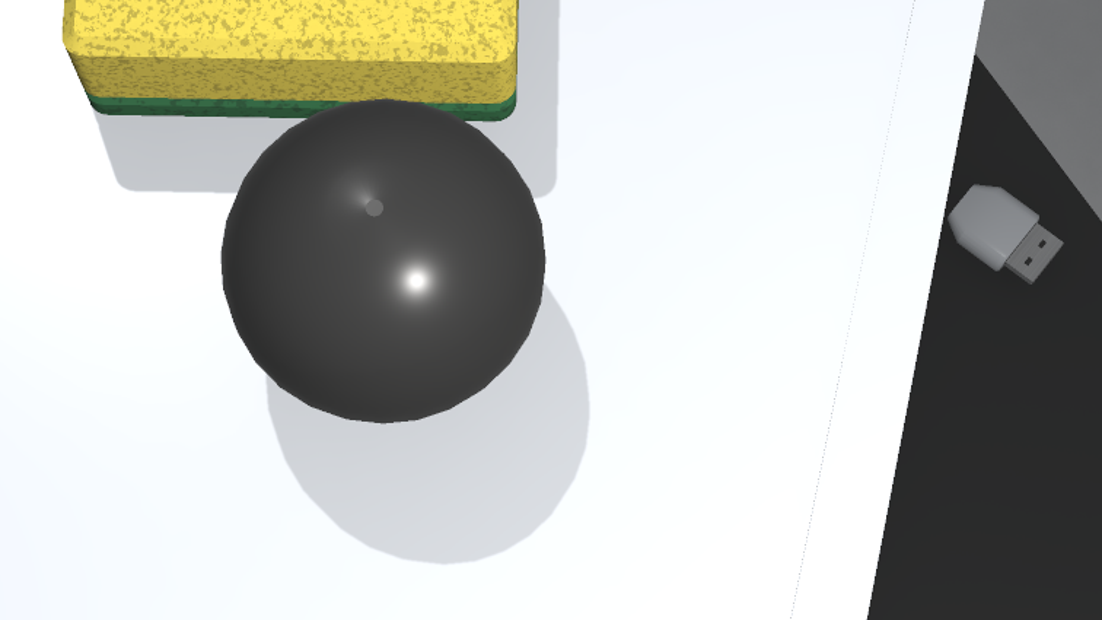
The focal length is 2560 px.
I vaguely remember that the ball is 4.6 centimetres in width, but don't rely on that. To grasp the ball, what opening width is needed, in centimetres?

Roughly 4.1 centimetres.

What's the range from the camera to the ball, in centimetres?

Roughly 31.7 centimetres.

